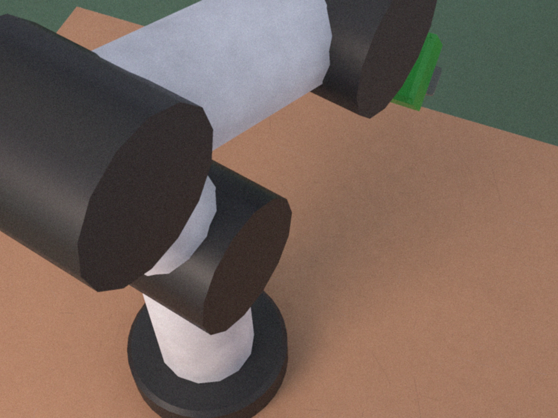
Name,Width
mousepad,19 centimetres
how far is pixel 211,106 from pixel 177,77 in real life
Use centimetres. 2.4 centimetres.
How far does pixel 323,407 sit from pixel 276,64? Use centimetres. 34.2 centimetres.
